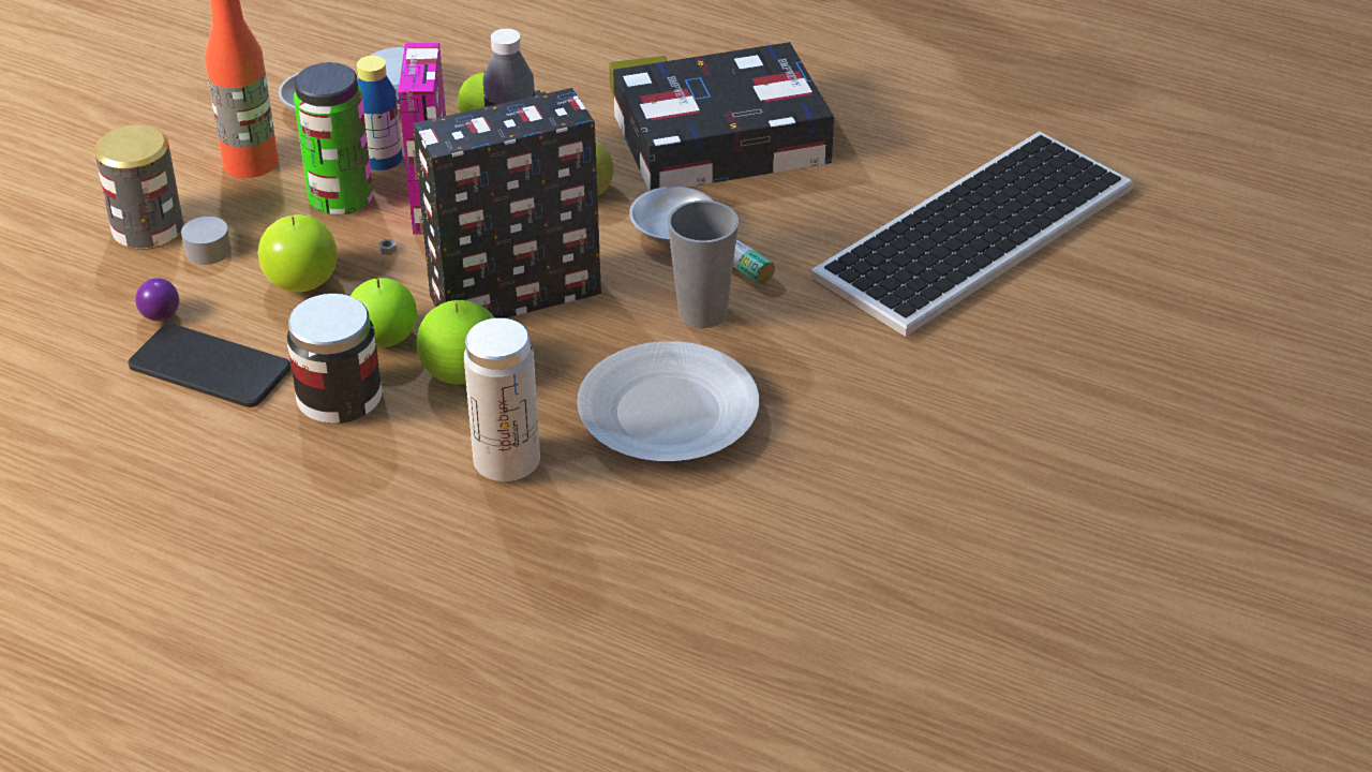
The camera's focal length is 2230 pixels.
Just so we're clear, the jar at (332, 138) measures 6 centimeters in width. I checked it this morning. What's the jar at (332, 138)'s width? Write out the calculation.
True size ≈ 6.0 cm, as given
There's nothing to calculate: the width is 6.0 cm.
